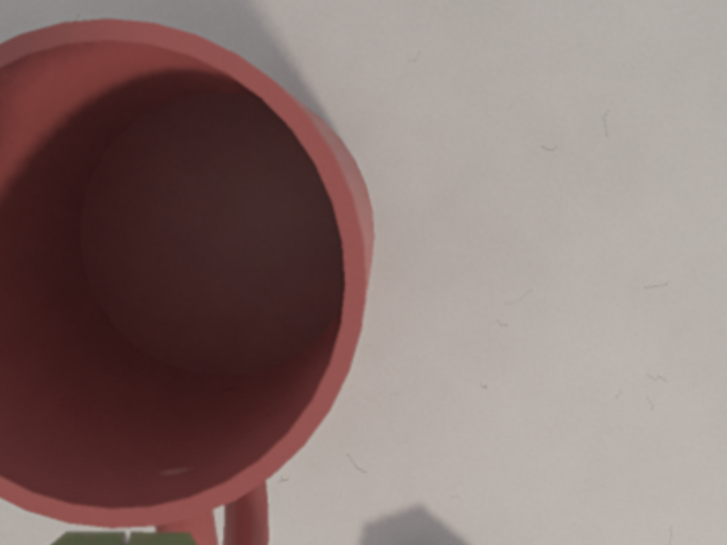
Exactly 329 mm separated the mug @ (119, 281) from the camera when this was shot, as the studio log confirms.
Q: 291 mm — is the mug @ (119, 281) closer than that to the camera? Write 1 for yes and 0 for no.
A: 0
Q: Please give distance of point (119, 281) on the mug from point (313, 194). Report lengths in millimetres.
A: 64
